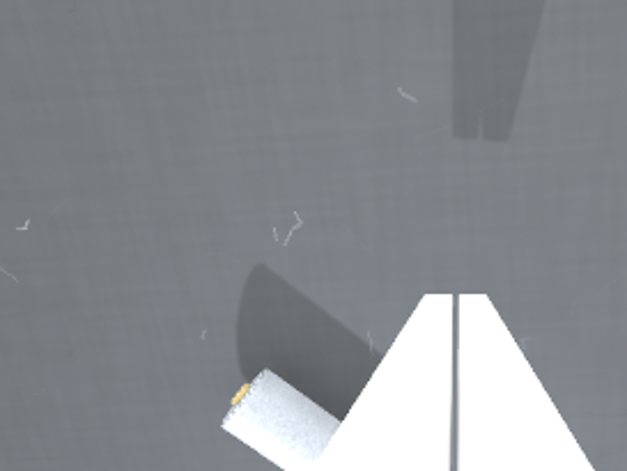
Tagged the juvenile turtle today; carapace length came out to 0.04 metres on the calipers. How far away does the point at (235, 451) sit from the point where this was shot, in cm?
About 14.2 cm from the camera.
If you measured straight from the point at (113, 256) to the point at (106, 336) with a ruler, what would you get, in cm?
1.9 cm or so.
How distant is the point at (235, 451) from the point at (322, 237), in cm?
Roughly 5.8 cm.
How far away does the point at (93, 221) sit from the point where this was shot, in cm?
The depth is 13.2 cm.
